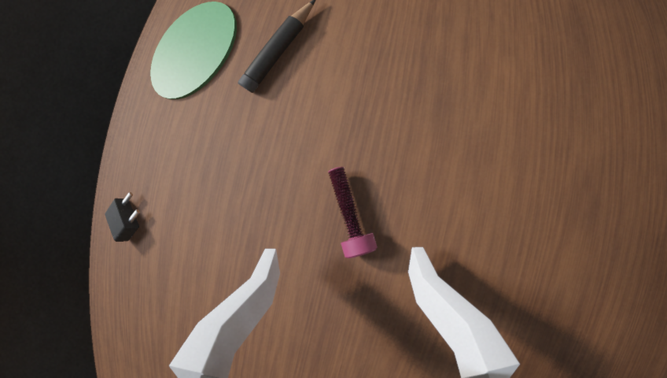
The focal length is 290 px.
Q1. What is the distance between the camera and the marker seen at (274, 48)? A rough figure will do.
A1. about 7 inches

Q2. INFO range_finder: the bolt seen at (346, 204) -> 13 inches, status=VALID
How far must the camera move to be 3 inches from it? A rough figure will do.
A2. 10 inches

